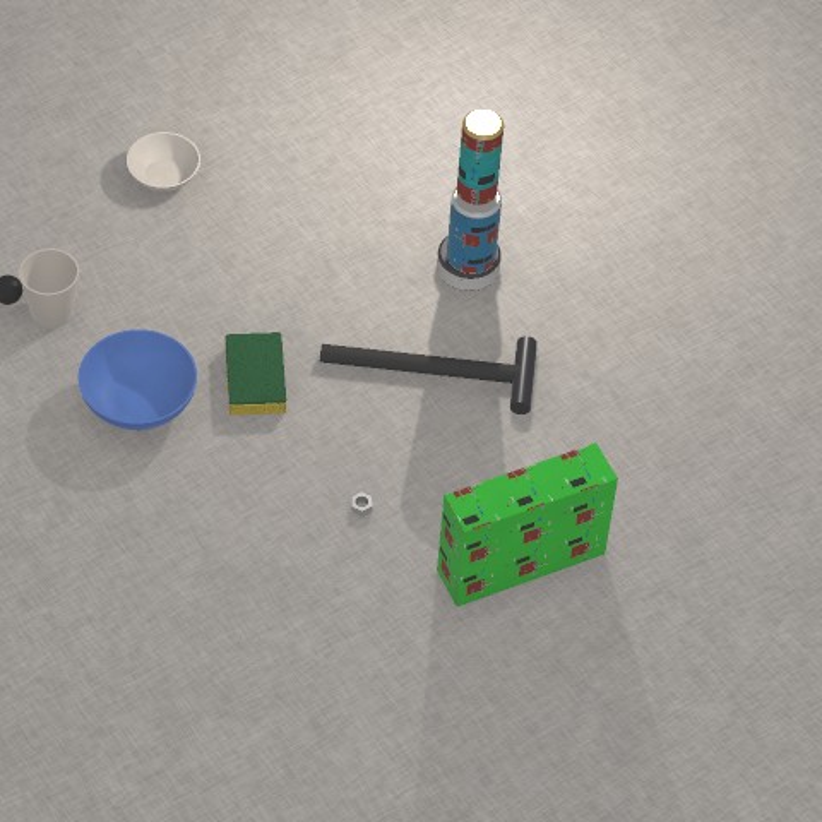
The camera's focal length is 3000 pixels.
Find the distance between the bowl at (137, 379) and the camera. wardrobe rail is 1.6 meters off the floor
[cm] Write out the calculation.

Physical span ≈ 15.1 cm
Endpoints: (79, 379), (196, 379)
Span in pixels = 196 - 79 = 117 px
Distance = focal length * physical span / span in pixels = 3000 * 15.1 / 117 = 387.2 cm
